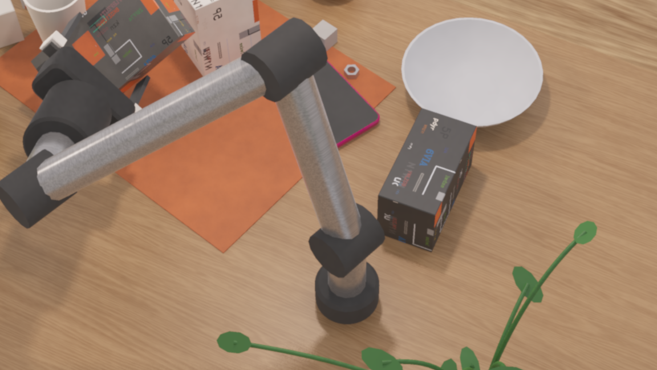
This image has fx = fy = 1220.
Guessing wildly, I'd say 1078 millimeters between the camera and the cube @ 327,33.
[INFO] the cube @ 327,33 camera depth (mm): 1501
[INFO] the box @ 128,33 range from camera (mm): 1357
